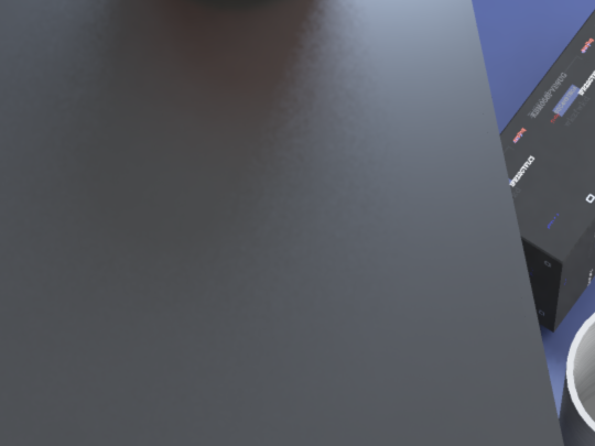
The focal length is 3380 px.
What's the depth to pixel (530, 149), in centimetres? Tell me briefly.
Its depth is about 162.7 centimetres.
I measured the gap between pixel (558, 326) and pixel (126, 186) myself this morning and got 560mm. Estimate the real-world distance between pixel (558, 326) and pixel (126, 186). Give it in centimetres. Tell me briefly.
It comes to 56 centimetres.
